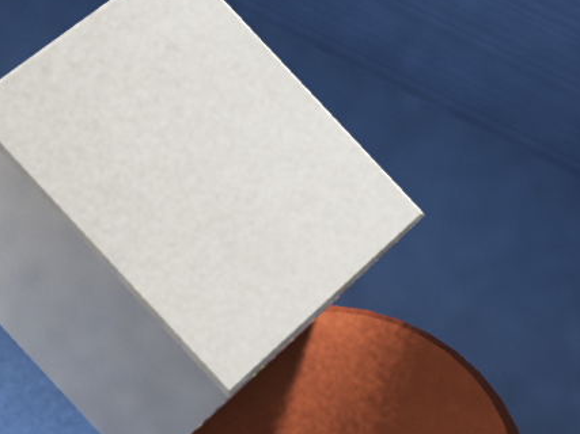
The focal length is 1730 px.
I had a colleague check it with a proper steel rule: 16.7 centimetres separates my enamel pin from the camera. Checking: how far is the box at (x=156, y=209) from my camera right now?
30.9 centimetres

